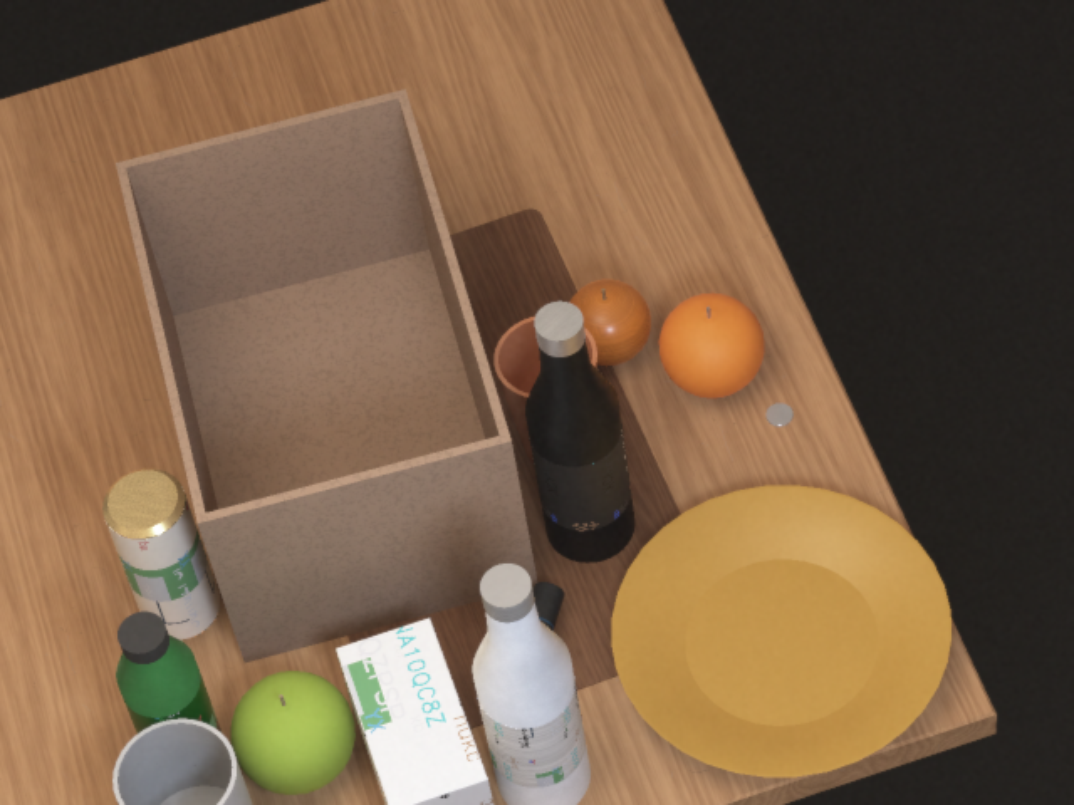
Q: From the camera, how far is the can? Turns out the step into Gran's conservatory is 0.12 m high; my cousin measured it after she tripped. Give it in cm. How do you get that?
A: True size ≈ 5.1 cm
Endpoints: (125, 568), (200, 540)
Size in the image = √((200 − 125)² + (568 − 540)²) = 80 px
Focal length ≈ 3270 px
Depth = focal length × true size / size in the image = 3270 × 5.1 / 80 = 208.5 cm
